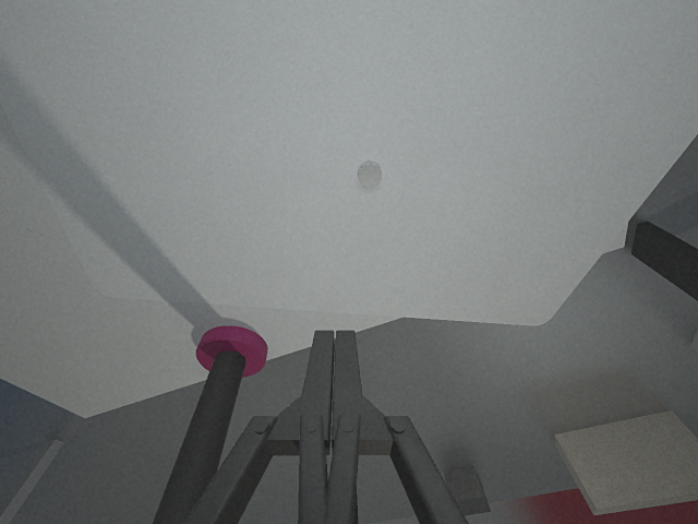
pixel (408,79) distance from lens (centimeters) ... 22.2
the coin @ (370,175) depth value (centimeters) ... 26.3
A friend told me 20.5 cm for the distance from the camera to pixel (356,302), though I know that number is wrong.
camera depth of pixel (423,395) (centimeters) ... 190.3
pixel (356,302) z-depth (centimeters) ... 36.1
